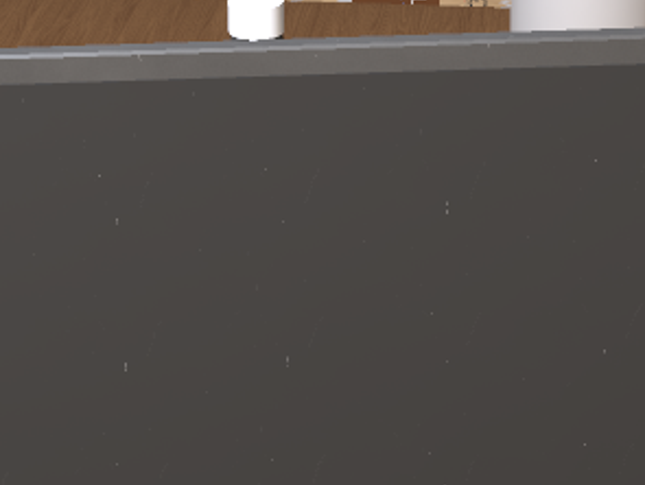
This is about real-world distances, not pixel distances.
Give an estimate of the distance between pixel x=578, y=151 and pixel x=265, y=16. 20.3 inches
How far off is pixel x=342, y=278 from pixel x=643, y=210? 3.8 inches
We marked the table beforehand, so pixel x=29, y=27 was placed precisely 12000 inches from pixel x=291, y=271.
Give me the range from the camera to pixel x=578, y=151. 26.9 inches
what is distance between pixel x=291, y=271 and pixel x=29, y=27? It looks closer to 127.4 inches, so I'd double-check that 12000 inches.
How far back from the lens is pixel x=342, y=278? 27.5 inches
